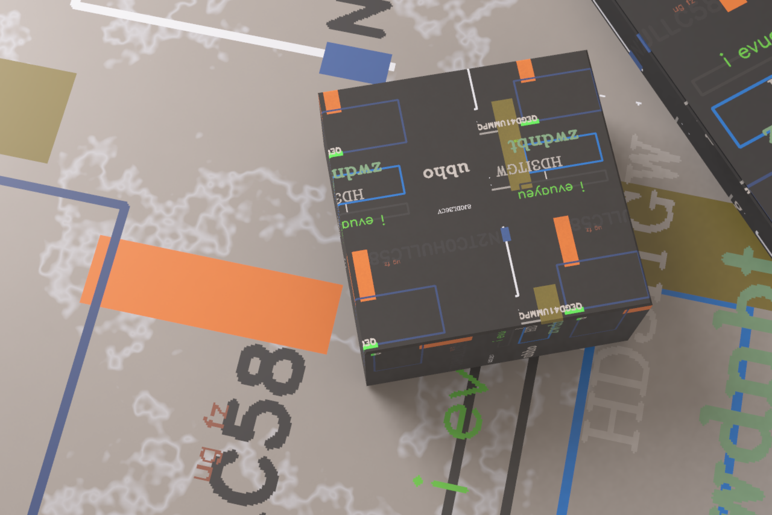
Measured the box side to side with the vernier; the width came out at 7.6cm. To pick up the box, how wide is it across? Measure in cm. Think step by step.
Real span = 7.6 cm (your figure)
There's nothing to calculate: the width is 7.6 cm.
